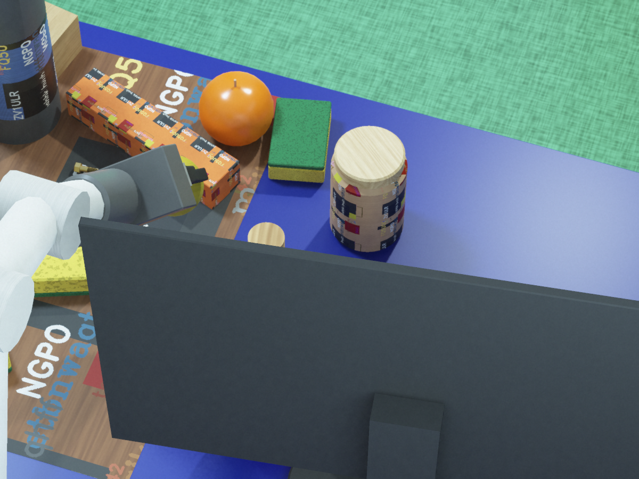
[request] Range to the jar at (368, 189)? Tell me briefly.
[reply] Along the camera's viewing axis, the jar at (368, 189) is 1.88 m out.
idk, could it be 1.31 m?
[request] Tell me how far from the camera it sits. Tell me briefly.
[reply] The distance from the camera to the jar at (368, 189) is 1.88 m.
